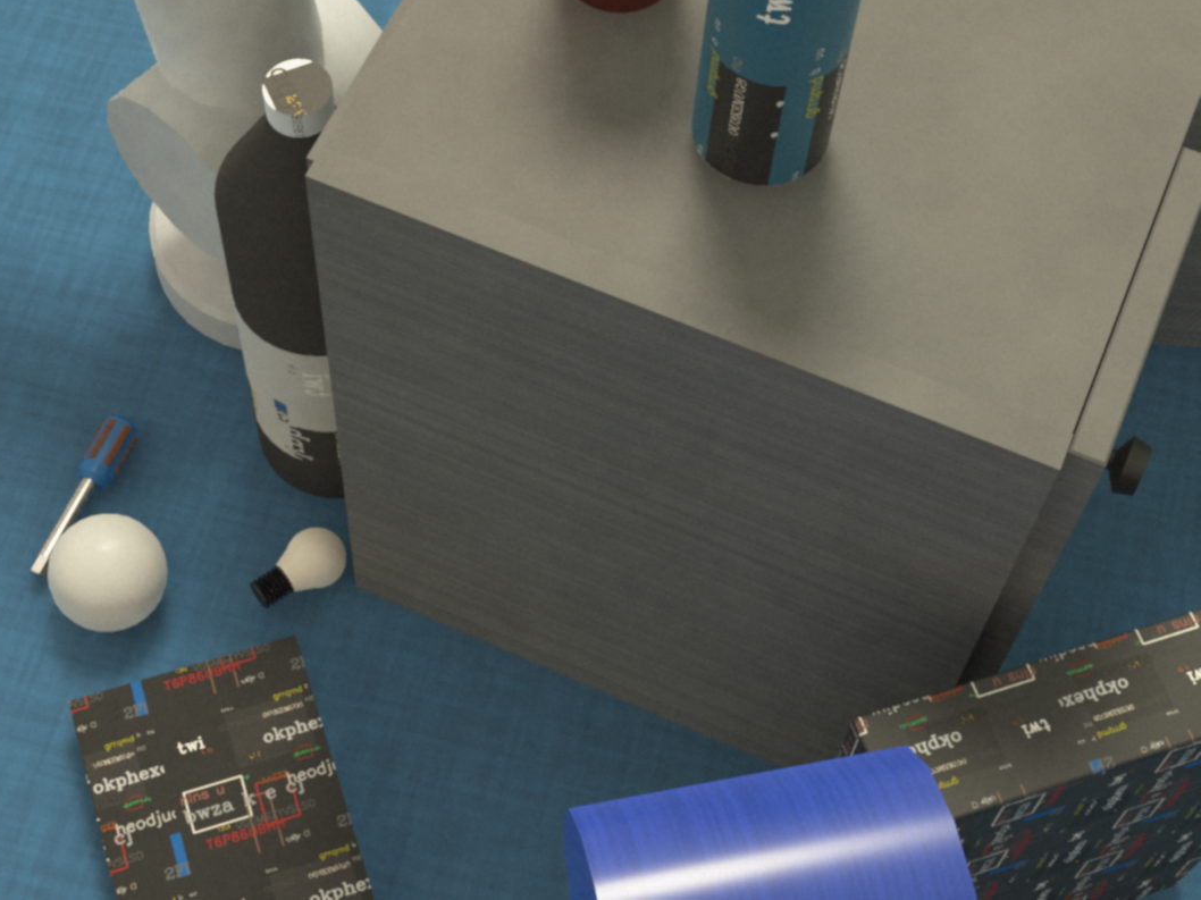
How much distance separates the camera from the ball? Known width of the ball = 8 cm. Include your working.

True size = 8.0 cm (your figure)
Endpoints: (65, 614), (149, 530)
Size in pixels = sqrt((149 - 65)**2 + (614 - 530)**2) = 119 px
Focal length ~ 2290 px
Depth = focal length * true size / size in pixels = 2290 * 8.0 / 119 = 153.9 cm
